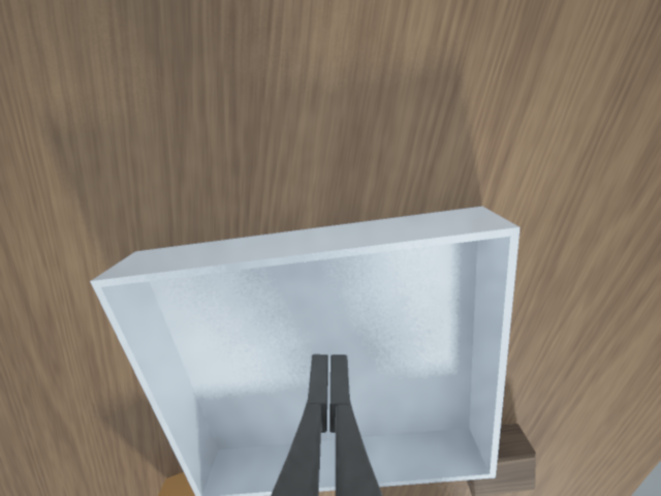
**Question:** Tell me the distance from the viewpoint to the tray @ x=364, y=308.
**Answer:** The range from the camera to the tray @ x=364, y=308 is 15 centimetres.

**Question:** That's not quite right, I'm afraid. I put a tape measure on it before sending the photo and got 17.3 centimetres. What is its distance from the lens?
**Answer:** The distance between the lens and the tray @ x=364, y=308 is 17.3 centimetres.

